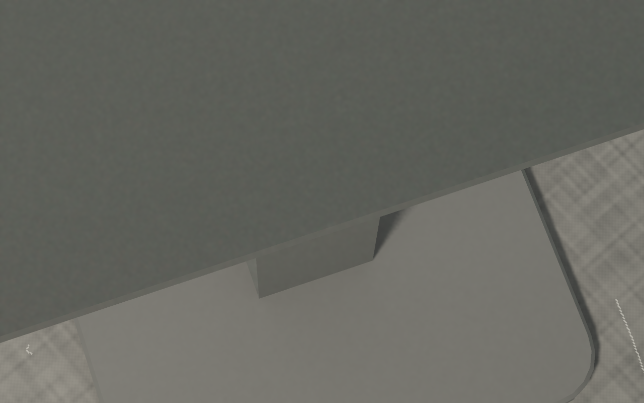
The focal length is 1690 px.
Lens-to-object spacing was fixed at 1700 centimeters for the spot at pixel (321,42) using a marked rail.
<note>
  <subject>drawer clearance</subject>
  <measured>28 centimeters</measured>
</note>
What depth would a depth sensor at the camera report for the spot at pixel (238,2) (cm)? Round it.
approx. 43 centimeters
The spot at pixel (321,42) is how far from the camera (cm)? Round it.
It looks closer to 48 centimeters, so I'd double-check that 1700 centimeters.
